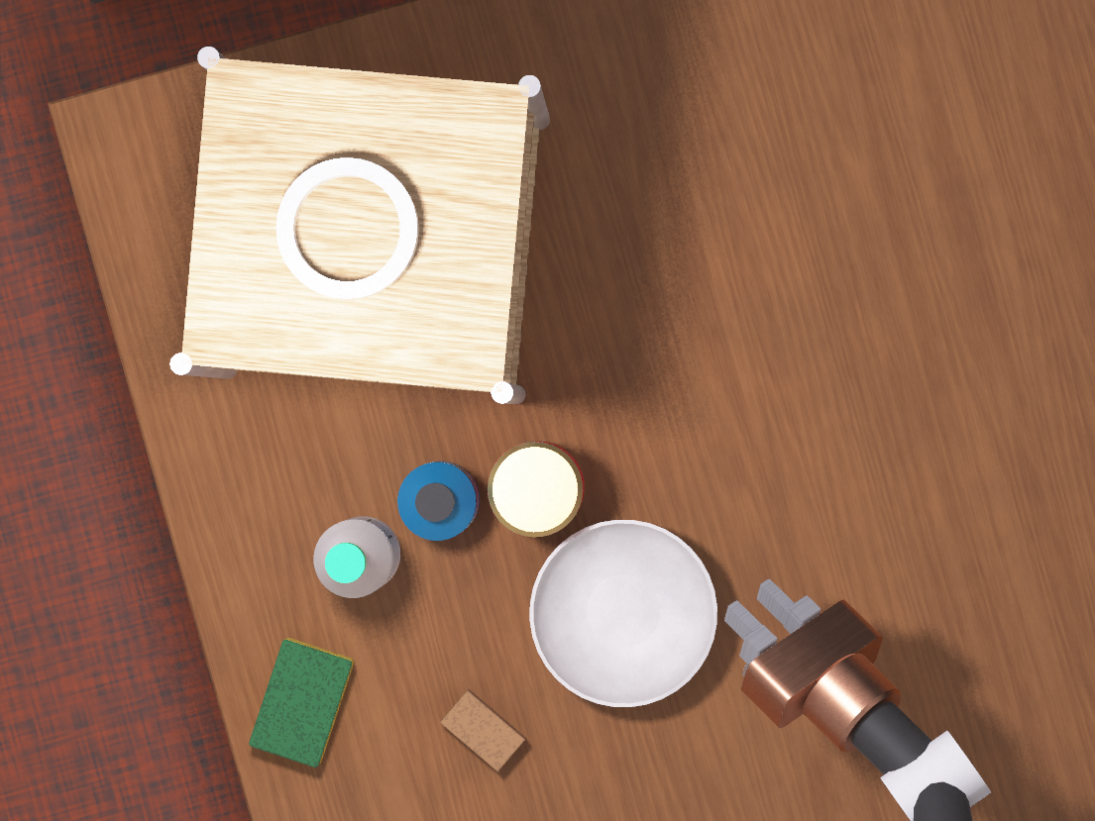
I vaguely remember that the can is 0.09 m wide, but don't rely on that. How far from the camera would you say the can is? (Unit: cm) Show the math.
Physical size ≈ 7.4 cm
Edges: (488, 488), (584, 488)
Size in pixels = 584 − 488 = 96 px
Focal length ≈ 4600 px
Depth = focal length × physical size / size in pixels = 4600 × 7.4 / 96 = 354.6 cm
